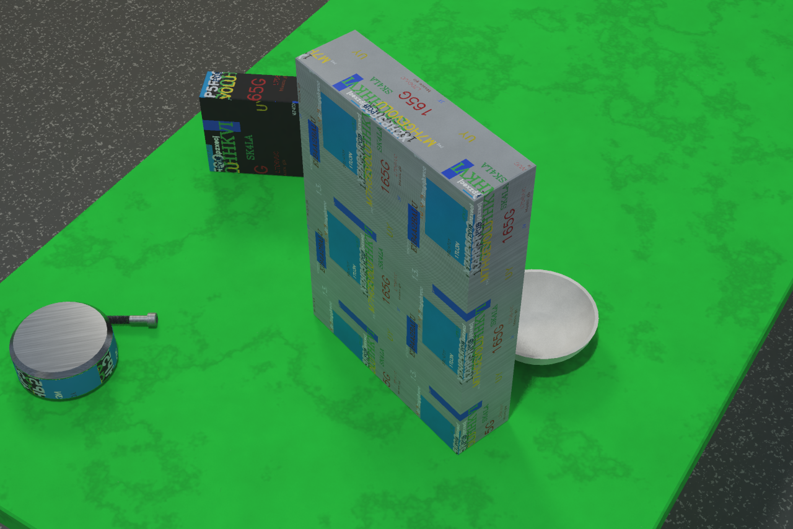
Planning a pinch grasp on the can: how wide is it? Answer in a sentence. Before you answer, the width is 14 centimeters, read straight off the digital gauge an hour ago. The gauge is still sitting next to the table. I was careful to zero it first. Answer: The can measures 14 centimeters across.
